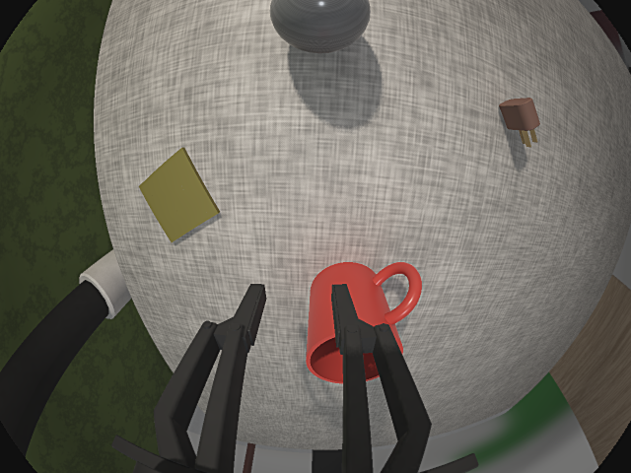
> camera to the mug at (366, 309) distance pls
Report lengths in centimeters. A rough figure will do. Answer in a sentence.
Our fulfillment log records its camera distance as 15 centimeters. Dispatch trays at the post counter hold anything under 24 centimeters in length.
You said it's 15 centimeters.
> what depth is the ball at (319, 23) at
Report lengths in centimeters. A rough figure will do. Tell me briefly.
Depth: 9 centimeters.
